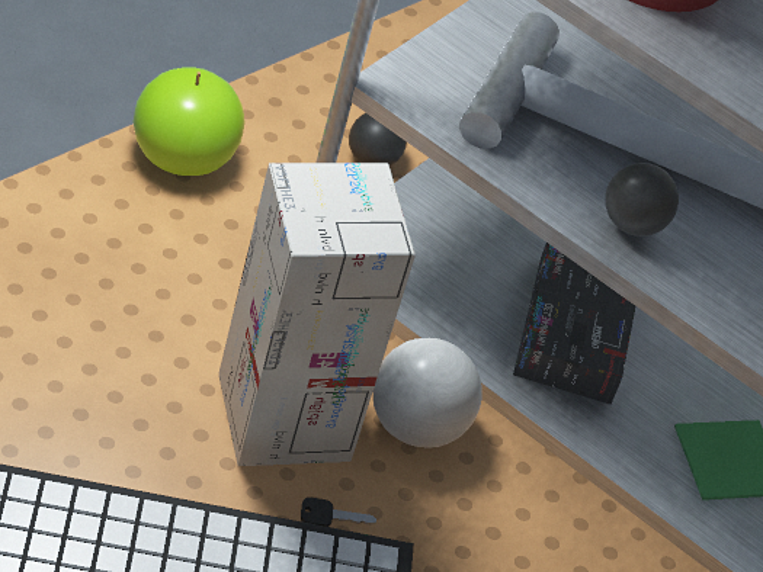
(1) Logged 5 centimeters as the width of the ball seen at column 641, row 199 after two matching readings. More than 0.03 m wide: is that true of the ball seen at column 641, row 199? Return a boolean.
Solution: true
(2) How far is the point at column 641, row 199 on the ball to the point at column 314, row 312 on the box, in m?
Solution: 0.24 m
